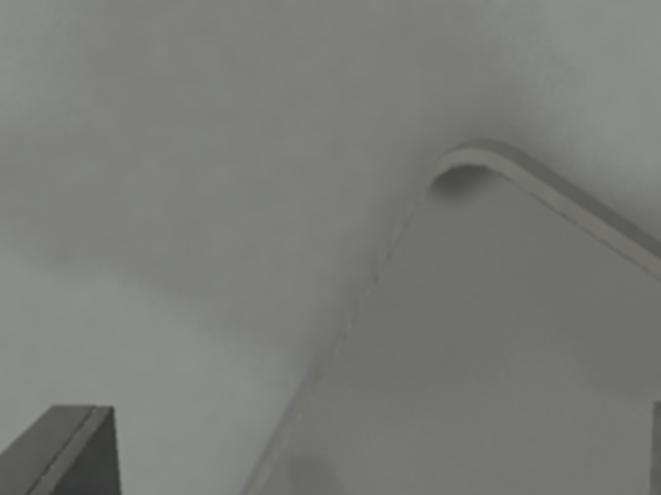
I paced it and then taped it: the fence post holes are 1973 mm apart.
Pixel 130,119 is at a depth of 200 mm.
